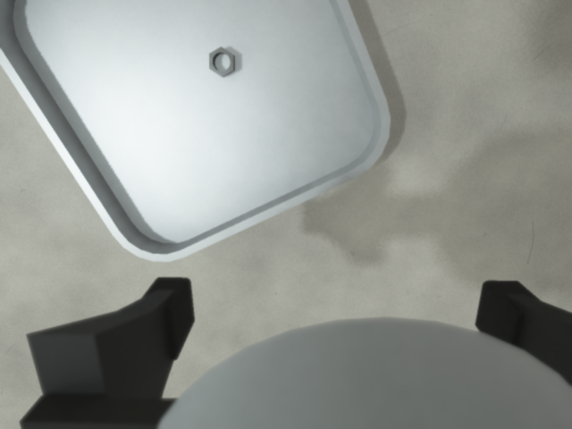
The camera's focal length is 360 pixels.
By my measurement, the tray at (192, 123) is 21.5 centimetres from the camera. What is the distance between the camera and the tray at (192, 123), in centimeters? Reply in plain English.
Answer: The tray at (192, 123) has a depth from the camera of 21.5 centimetres.
